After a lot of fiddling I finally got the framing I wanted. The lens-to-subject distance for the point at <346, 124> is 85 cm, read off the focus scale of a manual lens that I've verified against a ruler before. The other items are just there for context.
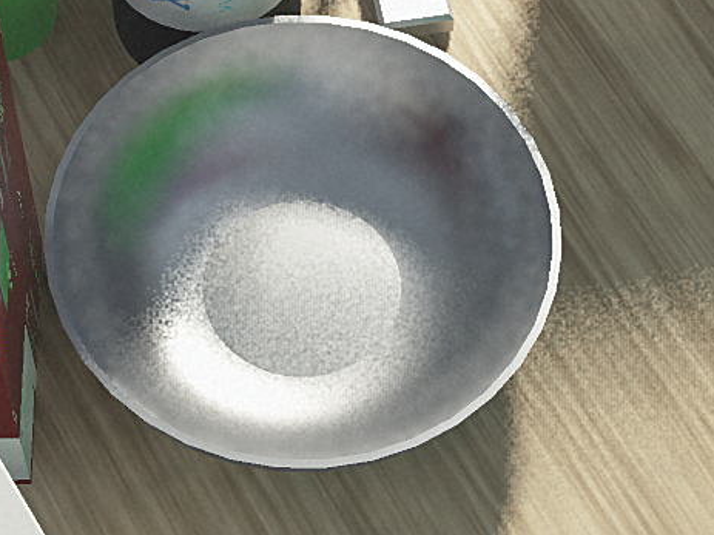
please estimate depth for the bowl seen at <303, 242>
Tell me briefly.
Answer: The camera is 83.8 cm from the bowl seen at <303, 242>.
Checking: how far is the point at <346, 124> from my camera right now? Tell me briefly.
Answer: The camera is 85 cm from the point at <346, 124>.
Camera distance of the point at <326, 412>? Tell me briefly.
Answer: The camera is 80.2 cm from the point at <326, 412>.
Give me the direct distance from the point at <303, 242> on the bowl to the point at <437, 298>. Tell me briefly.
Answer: I get 5.6 cm.
